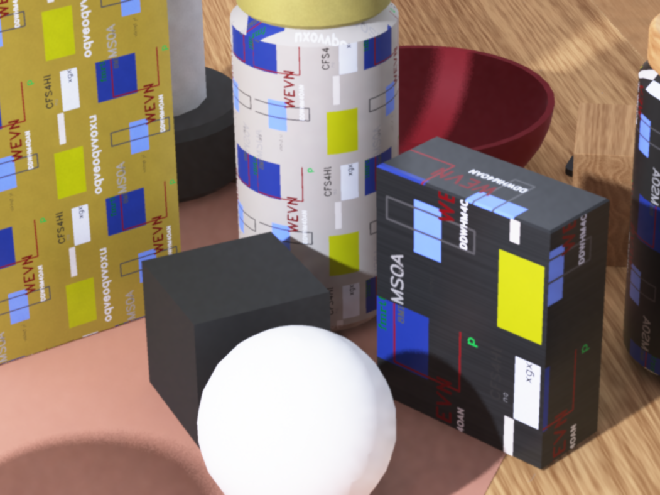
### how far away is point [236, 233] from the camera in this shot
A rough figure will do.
34 inches.

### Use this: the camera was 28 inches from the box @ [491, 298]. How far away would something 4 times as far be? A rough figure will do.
112 inches.

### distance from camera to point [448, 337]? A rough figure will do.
29 inches.

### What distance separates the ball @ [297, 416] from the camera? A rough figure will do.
26 inches.

